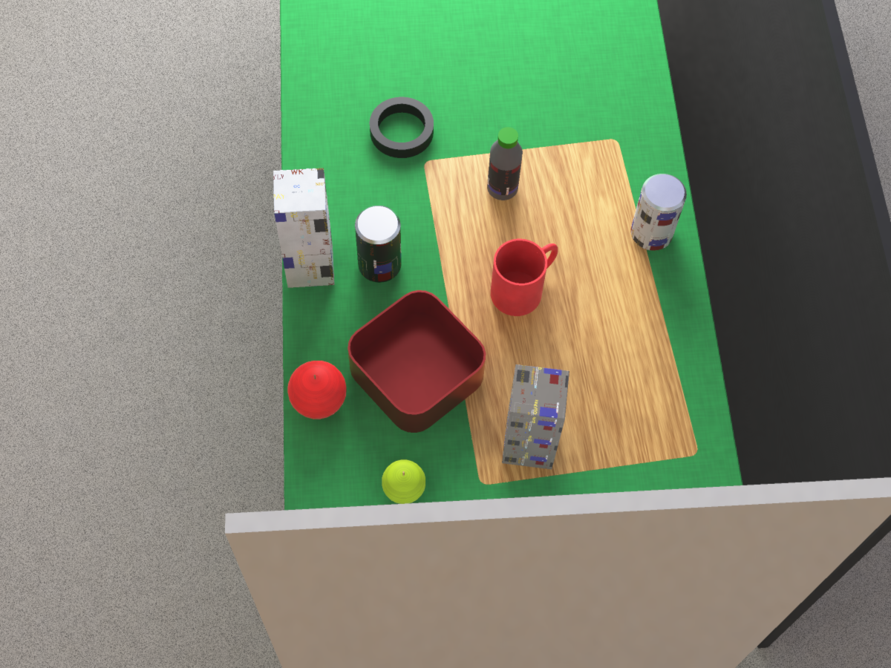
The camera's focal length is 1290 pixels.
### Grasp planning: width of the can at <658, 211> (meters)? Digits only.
0.06

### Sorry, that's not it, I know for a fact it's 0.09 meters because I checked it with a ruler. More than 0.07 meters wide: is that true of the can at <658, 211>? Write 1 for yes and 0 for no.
1

